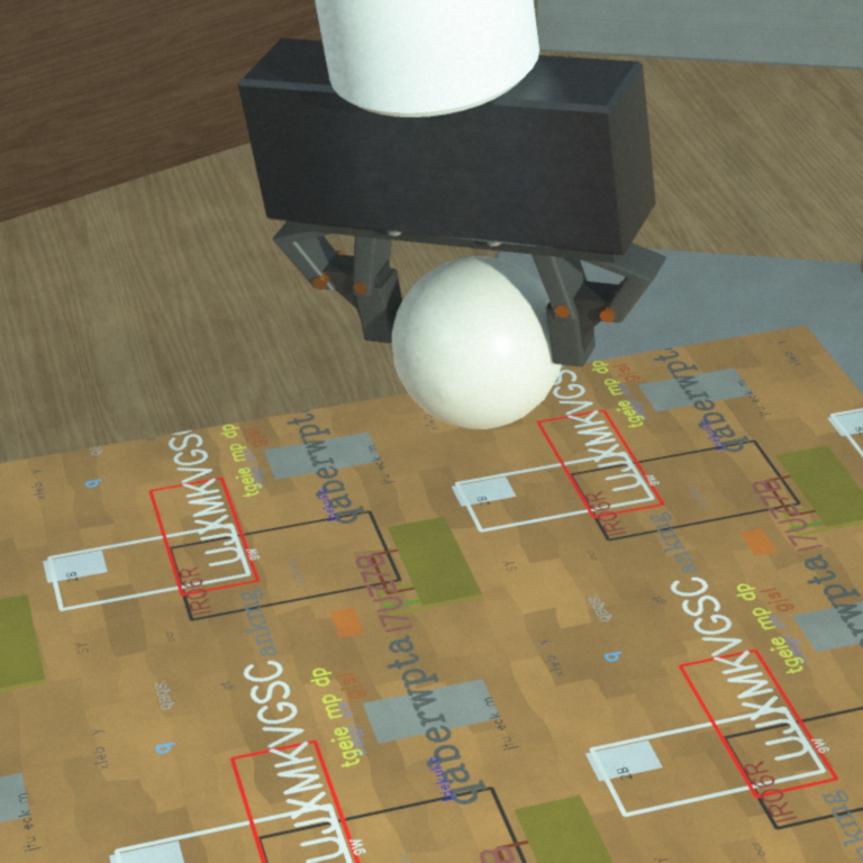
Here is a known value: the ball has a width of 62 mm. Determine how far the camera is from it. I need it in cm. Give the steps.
Actual span = 6.2 cm (as stated)
Edges: (394, 357), (548, 331)
Apparent span = √((548 - 394)² + (357 - 331)²) = 156 px
Focal length ≈ 2190 px
Distance = focal length · actual span / apparent span = 2190 · 6.2 / 156 = 87.0 cm
